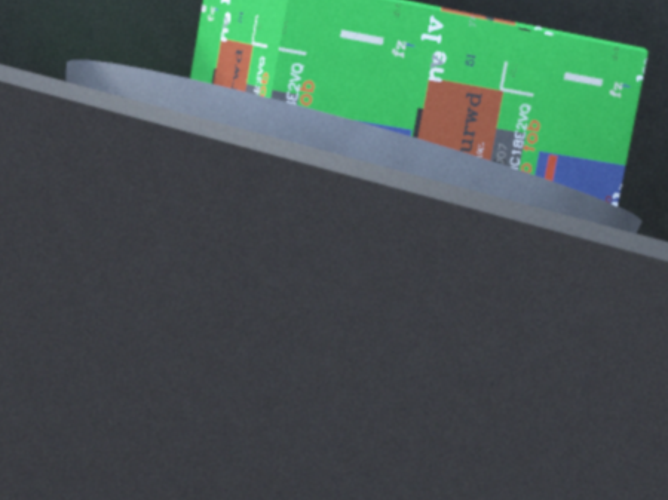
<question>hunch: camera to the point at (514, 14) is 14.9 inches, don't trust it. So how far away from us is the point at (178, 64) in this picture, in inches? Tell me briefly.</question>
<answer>I'd estimate 28.9 inches.</answer>
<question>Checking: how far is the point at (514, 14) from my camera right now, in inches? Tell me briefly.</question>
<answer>Its depth is about 33.4 inches.</answer>
